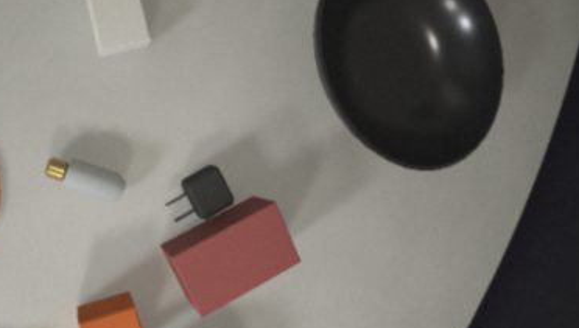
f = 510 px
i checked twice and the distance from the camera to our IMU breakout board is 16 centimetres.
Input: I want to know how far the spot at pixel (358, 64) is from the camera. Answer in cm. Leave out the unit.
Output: 40.1
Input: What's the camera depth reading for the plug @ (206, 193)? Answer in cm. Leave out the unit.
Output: 33.7
